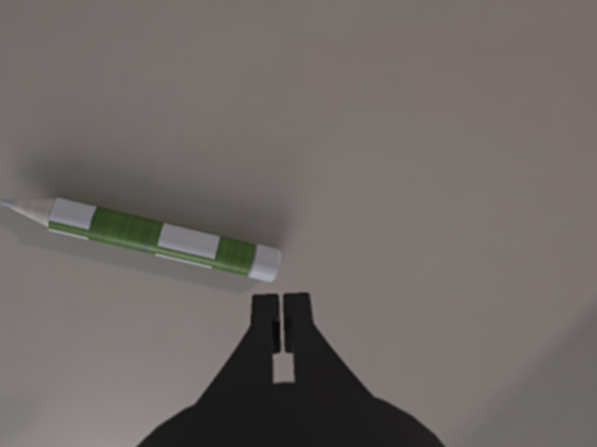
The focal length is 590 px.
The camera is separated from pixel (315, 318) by 0.274 m.
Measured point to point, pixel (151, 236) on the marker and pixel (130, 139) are 0.041 m apart.
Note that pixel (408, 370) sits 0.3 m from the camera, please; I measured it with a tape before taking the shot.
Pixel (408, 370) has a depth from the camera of 0.3 m.
